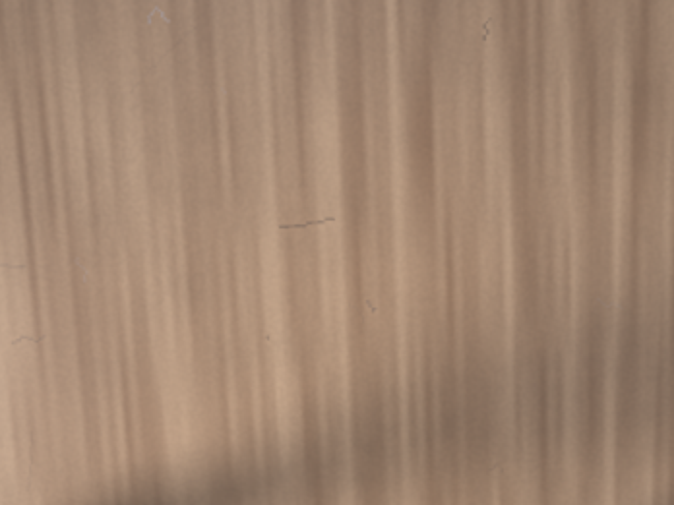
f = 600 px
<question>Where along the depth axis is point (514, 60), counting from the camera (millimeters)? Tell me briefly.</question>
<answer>Estimated at 109 millimetres.</answer>
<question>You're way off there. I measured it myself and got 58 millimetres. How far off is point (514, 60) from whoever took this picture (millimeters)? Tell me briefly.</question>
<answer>58 millimetres, going by the figure you gave.</answer>
